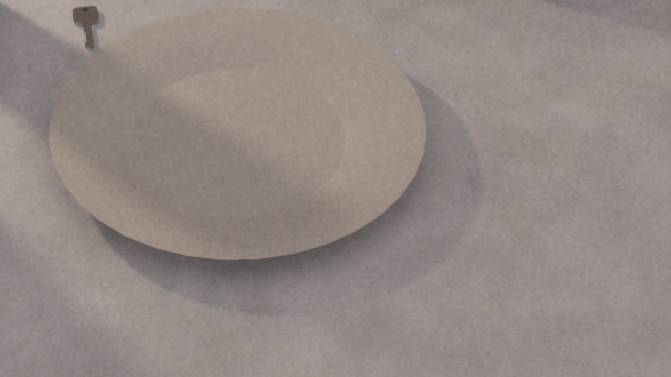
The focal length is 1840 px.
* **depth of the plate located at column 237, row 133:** 123.3 cm
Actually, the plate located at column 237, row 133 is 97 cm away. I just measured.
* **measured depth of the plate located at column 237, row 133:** 97 cm
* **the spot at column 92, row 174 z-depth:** 93.5 cm
